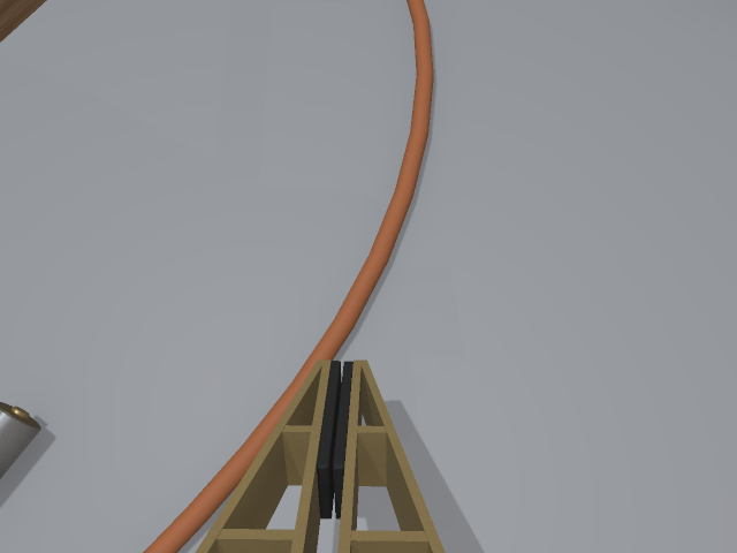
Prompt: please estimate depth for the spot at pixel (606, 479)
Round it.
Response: ~15 centimetres

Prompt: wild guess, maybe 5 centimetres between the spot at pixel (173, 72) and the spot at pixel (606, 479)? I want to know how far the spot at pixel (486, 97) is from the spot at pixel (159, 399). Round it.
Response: ~15 centimetres

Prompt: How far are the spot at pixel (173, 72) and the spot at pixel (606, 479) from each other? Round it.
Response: ~20 centimetres

